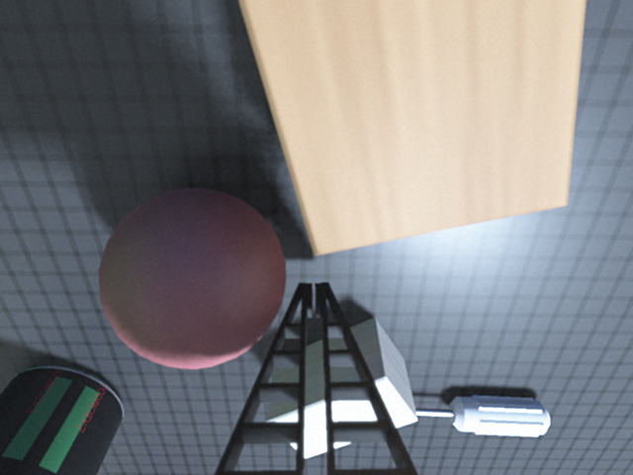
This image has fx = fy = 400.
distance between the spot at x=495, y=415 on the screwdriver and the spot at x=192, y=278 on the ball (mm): 158
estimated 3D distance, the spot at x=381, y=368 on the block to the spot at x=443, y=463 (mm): 123
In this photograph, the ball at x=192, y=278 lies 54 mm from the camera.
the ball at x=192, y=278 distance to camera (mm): 54
